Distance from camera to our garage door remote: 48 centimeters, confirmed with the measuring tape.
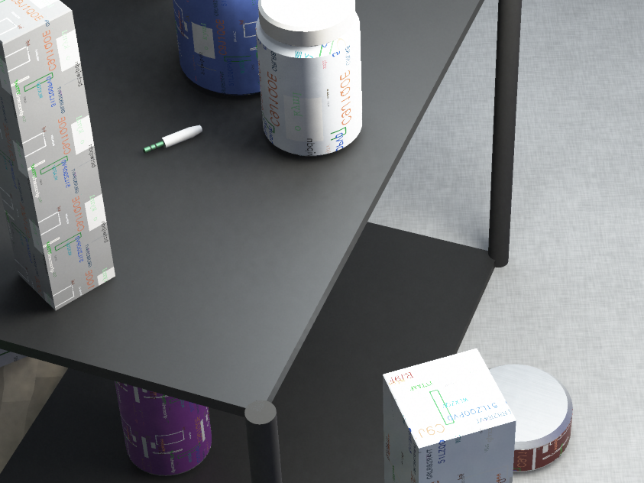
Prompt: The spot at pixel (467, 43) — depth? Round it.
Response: 174 centimeters

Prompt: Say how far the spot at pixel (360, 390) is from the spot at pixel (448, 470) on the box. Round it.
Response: 26 centimeters

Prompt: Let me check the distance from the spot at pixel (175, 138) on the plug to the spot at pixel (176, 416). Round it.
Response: 26 centimeters

